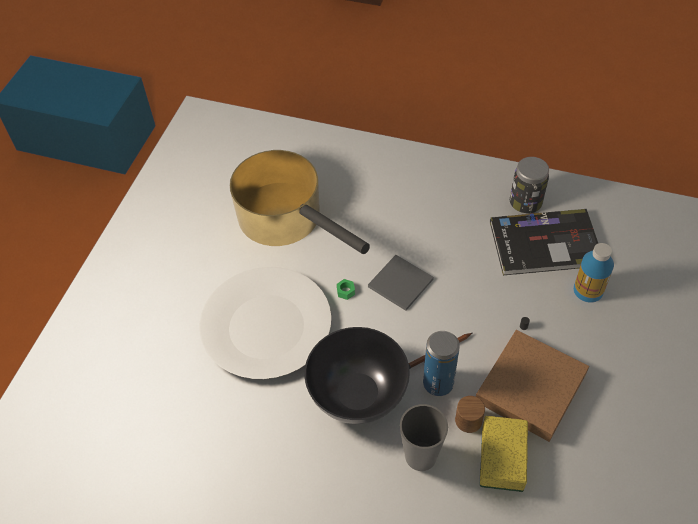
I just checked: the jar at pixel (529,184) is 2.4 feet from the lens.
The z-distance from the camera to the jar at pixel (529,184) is 2.4 feet.
